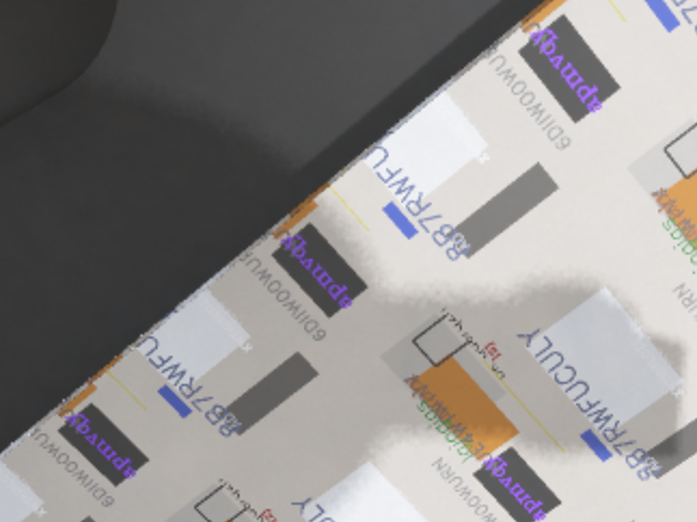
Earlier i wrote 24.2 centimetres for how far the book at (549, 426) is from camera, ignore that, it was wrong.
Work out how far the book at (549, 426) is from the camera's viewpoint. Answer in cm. 17.7 cm
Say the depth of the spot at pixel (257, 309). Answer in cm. 17.9 cm
